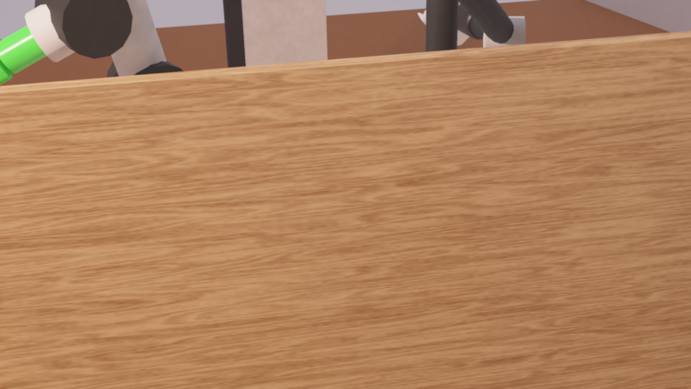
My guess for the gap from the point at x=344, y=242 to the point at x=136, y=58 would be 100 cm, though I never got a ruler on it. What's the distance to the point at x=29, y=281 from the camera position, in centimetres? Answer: around 92.6 cm
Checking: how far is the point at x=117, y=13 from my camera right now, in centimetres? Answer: around 143 cm
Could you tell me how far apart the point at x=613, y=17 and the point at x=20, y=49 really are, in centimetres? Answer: around 496.7 cm
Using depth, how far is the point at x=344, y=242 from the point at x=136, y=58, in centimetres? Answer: around 75.1 cm
